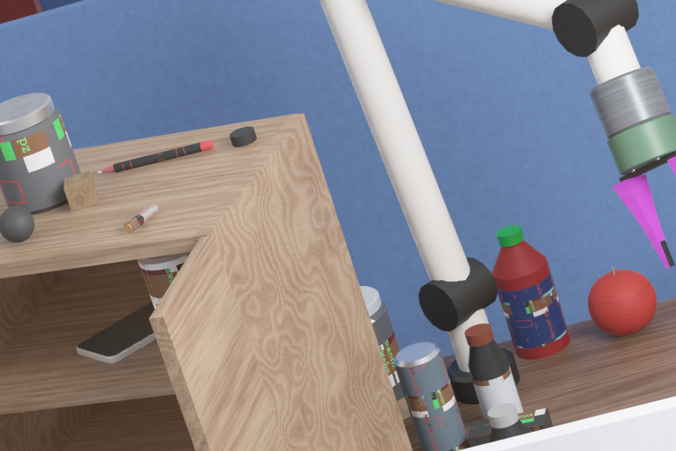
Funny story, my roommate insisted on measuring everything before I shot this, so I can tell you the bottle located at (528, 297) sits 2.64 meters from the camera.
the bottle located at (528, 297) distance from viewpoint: 2.64 meters
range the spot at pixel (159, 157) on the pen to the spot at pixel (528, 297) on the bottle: 0.45 meters
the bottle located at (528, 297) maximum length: 0.13 meters
